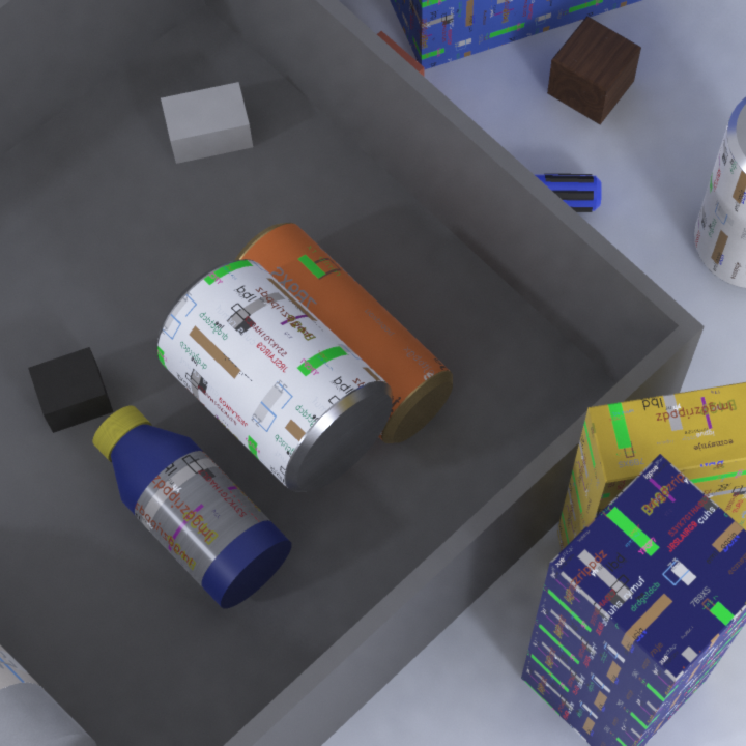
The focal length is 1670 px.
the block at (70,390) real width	36 mm
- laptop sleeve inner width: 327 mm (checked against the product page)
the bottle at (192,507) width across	49 mm
